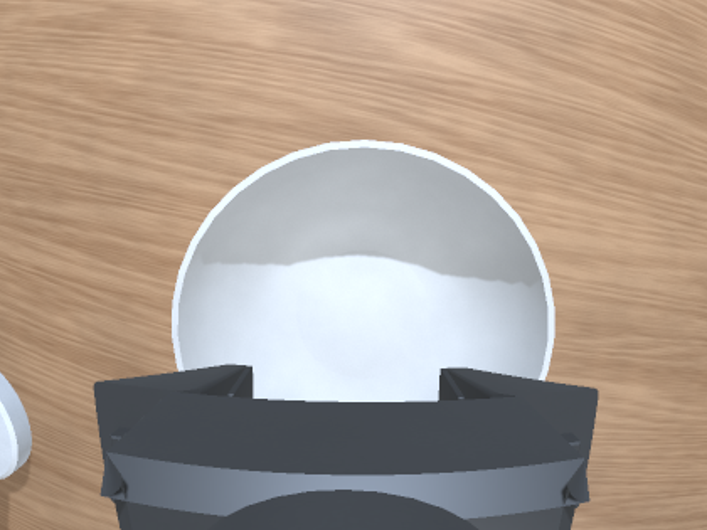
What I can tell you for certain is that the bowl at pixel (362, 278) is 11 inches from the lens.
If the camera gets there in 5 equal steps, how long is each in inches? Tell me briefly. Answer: It works out to 2.2 inches.
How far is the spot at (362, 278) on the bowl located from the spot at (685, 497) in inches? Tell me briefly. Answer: It comes to 13 inches.
